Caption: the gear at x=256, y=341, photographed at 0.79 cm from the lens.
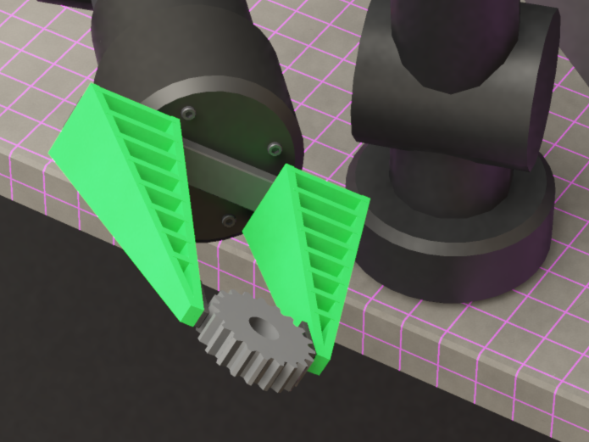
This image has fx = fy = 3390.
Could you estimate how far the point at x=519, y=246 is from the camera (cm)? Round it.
142 cm.
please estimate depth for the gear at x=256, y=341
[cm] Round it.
That 0.79 cm doesn't fit this picture. I'd estimate 105 cm.
